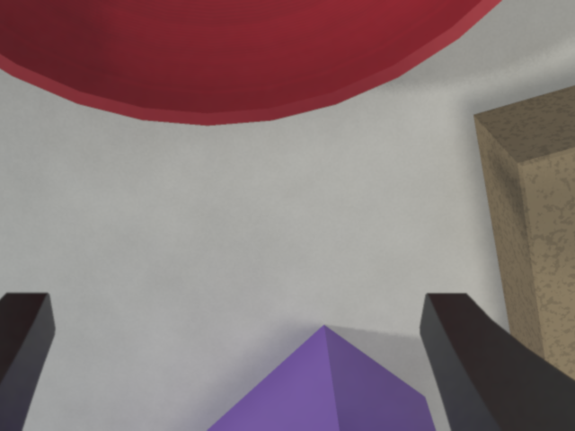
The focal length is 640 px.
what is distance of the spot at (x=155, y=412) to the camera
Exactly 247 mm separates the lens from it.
247 mm
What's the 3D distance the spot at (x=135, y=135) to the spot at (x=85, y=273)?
Around 54 mm
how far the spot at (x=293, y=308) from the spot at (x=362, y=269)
Around 28 mm
